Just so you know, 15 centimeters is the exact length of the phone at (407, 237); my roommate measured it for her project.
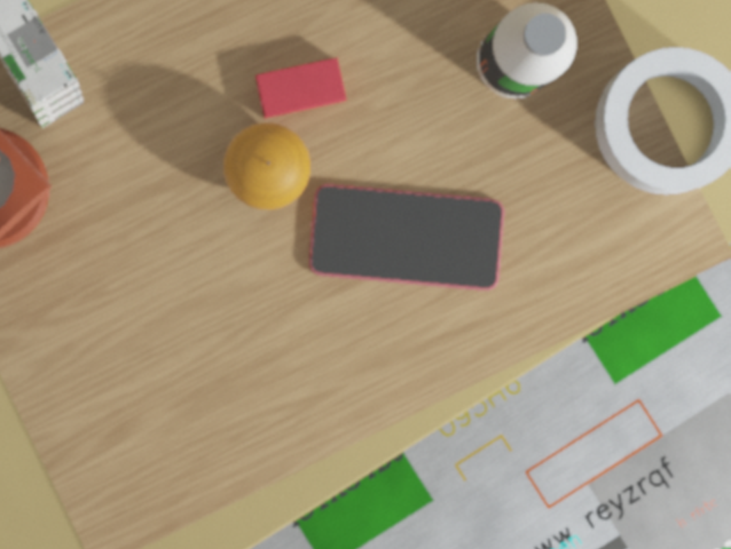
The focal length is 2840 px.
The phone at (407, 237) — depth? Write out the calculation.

Actual span ≈ 15.0 cm (from the question)
Opposite edges: (311, 228), (500, 245)
Span in pixels = sqrt((500 - 311)^2 + (245 - 228)^2) = 190 px
Depth = focal length * actual span / span in pixels = 2840 * 15.0 / 190 = 224.2 cm
